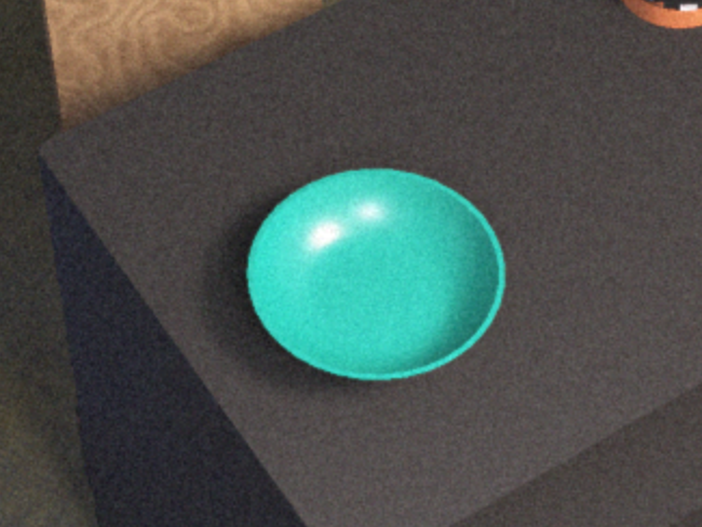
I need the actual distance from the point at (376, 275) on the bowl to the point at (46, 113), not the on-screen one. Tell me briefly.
Approximately 0.71 meters.

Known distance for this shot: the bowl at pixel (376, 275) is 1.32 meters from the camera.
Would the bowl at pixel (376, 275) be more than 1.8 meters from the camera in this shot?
No.

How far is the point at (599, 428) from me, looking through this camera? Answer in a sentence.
The depth is 1.27 meters.

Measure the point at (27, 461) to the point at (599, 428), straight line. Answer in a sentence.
I get 0.64 meters.

